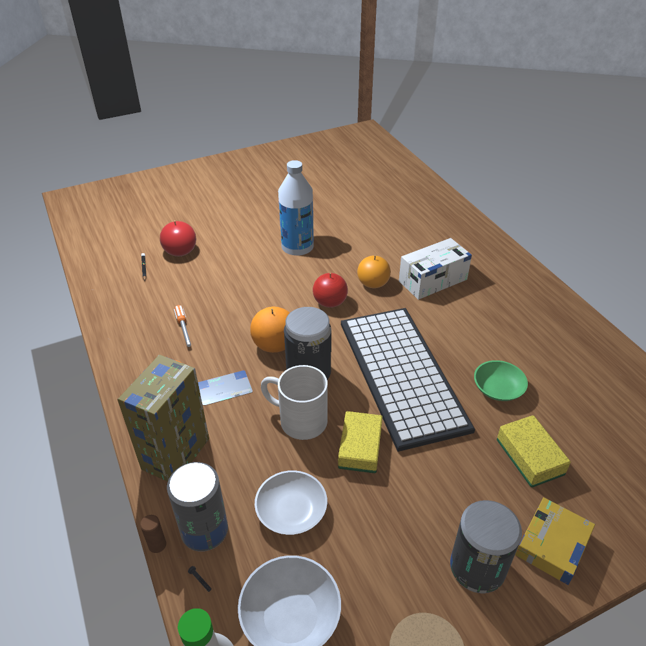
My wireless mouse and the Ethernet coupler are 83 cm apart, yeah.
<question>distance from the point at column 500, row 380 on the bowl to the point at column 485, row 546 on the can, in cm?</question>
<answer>39.1</answer>
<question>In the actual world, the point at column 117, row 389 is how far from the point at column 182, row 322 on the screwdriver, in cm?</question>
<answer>17.8</answer>
